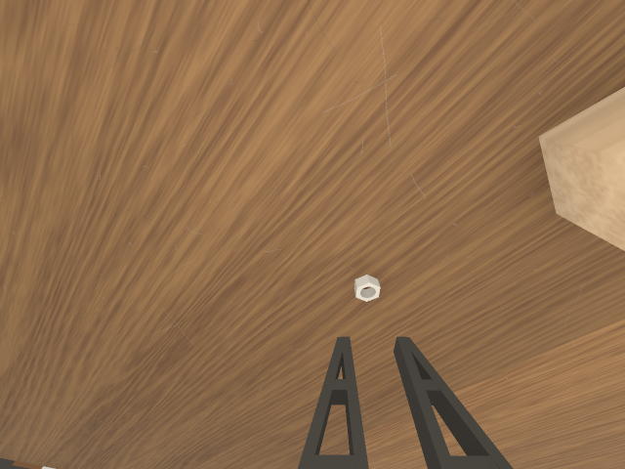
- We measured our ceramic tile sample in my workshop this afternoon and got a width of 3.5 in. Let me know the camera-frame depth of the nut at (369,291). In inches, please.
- 7 in
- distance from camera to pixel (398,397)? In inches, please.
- 10.5 in
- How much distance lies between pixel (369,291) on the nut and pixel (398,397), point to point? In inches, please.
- 6.7 in
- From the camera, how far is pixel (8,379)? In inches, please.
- 9.6 in
